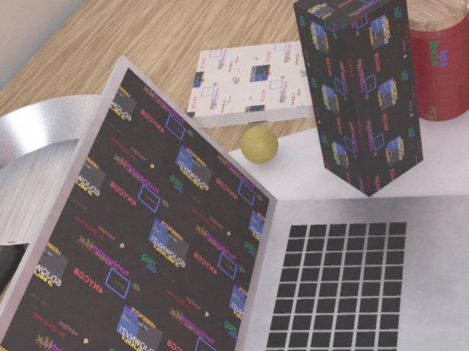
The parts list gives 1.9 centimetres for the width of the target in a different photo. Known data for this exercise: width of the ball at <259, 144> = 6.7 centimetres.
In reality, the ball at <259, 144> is 6.7 centimetres wide.
